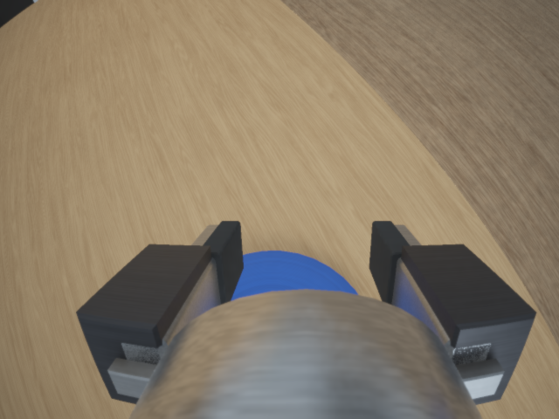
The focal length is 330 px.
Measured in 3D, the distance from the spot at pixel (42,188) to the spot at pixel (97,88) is 25 centimeters.
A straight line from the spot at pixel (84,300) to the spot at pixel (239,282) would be 26 centimeters long.
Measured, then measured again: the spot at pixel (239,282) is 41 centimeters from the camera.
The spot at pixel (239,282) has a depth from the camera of 41 centimeters.
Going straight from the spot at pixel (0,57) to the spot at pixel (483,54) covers 240 centimeters.
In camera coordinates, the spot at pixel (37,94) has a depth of 65 centimeters.
